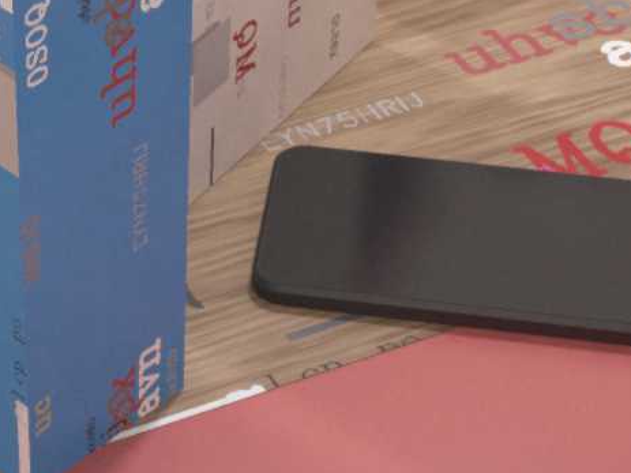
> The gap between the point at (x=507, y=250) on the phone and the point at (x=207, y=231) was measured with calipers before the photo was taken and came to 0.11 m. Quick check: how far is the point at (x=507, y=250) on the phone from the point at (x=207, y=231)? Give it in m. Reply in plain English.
It comes to 0.11 m.
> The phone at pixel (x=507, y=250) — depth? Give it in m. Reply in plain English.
Depth: 0.864 m.
